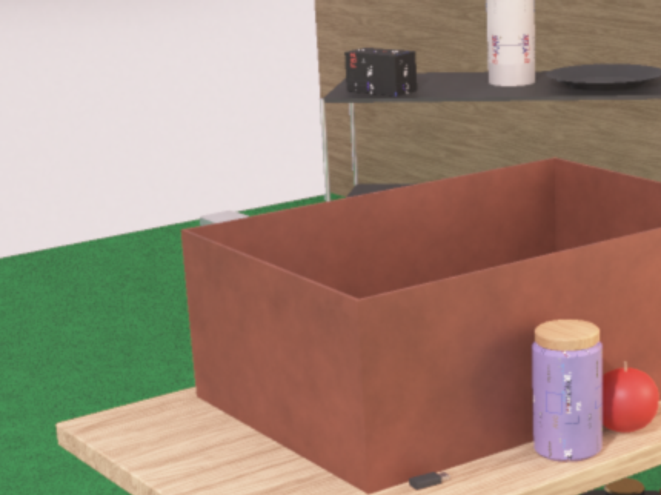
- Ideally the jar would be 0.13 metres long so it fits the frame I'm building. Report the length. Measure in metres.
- The longest visible dimension of the jar is 0.16 metres.
